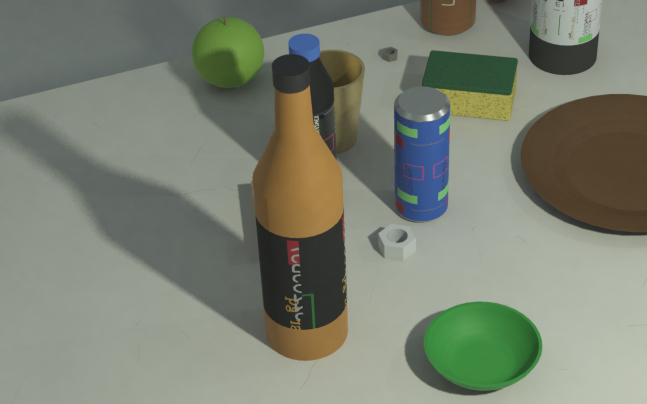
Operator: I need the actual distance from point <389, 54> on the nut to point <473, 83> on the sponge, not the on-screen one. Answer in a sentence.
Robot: The straight-line distance between point <389, 54> on the nut and point <473, 83> on the sponge is 0.14 metres.
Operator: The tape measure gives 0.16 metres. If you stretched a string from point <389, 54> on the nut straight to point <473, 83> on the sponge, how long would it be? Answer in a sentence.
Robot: The distance from point <389, 54> on the nut to point <473, 83> on the sponge is 0.16 metres.
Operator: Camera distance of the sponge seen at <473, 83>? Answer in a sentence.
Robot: The camera is separated from the sponge seen at <473, 83> by 1.91 metres.
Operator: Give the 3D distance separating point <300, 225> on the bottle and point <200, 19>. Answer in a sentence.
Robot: The vector from point <300, 225> on the bottle to point <200, 19> has a length of 2.61 metres.
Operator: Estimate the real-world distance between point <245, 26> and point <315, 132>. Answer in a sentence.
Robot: The vector from point <245, 26> to point <315, 132> has a length of 0.52 metres.
